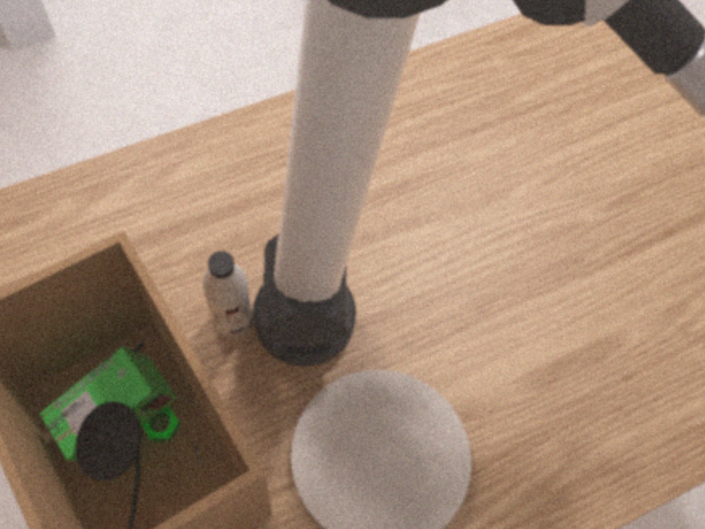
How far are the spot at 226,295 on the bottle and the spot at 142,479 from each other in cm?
approx 24.3 cm
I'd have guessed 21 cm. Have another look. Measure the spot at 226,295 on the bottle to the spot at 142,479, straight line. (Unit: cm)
Roughly 24.3 cm in a straight line.
